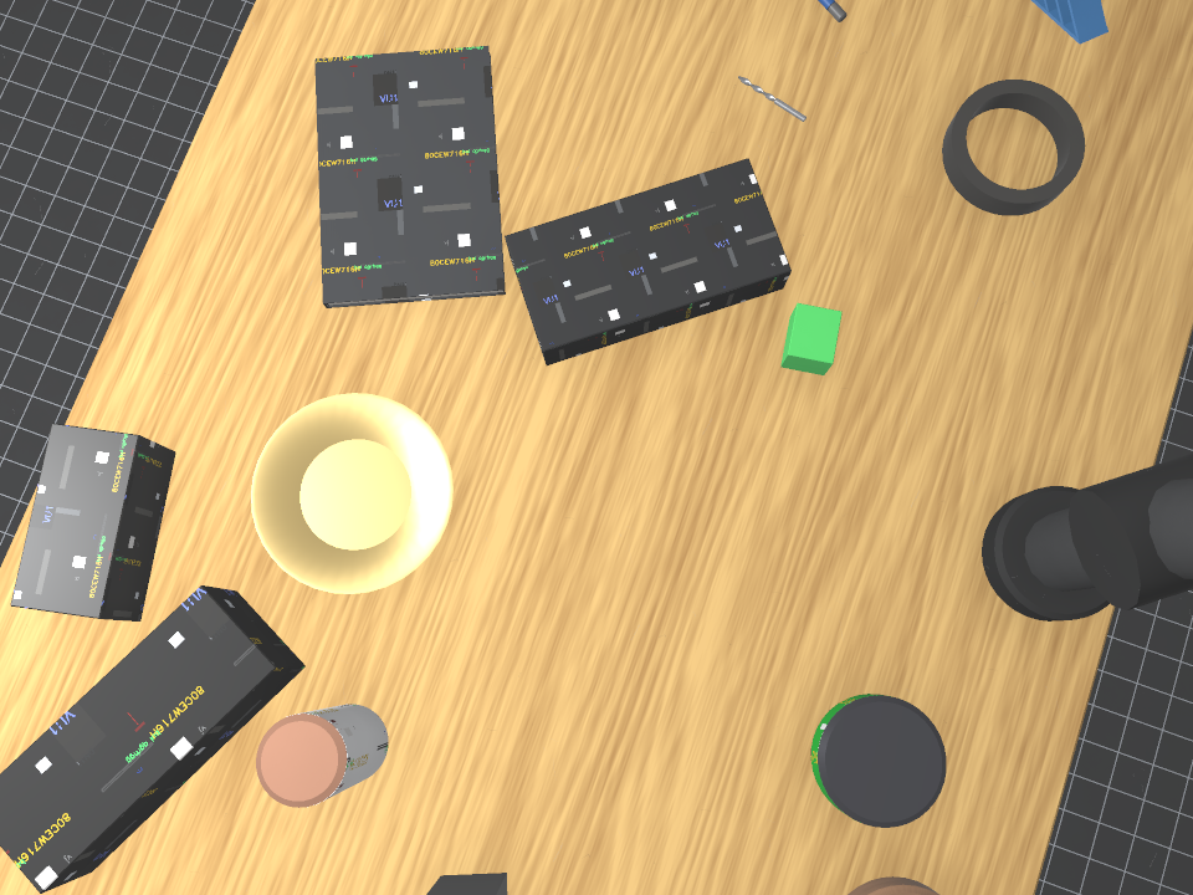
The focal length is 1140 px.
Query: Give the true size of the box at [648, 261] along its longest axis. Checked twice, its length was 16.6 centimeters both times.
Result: 16.6 centimeters
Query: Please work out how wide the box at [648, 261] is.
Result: approximately 8.6 centimeters
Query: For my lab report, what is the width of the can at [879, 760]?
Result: approximately 7.8 centimeters
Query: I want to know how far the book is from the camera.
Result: approximately 75.9 centimeters
